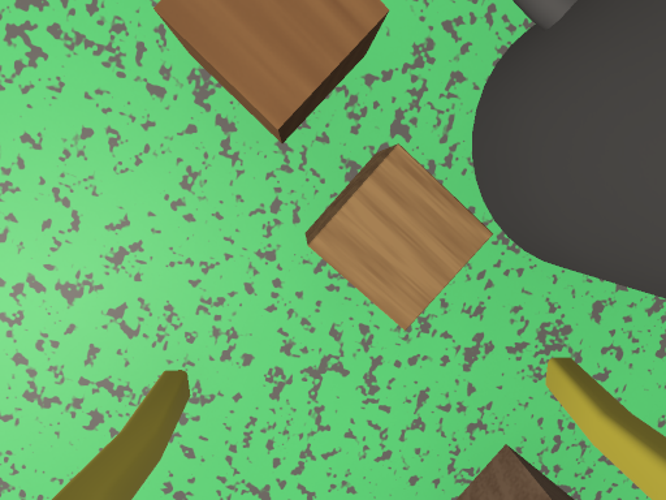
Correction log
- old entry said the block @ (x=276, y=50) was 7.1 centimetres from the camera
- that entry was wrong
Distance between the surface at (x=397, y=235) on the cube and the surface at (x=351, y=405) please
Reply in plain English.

From the surface at (x=397, y=235) on the cube to the surface at (x=351, y=405) it is 6.4 centimetres.

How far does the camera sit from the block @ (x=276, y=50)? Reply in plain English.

The block @ (x=276, y=50) has a depth from the camera of 9.7 centimetres.

